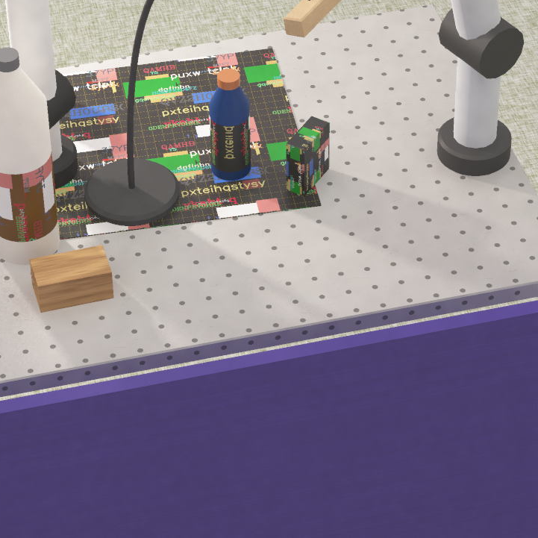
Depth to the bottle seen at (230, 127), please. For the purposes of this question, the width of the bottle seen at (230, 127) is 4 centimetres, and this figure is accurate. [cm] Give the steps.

Physical span: about 4.0 cm (from the question)
Edge pixels: (210, 125), (249, 124)
Apparent span = sqrt((249 - 210)^2 + (125 - 124)^2) = 39 px
Focal length: about 2240 px
Distance from the camera = focal length * physical span / apparent span = 2240 * 4.0 / 39 = 229.7 cm
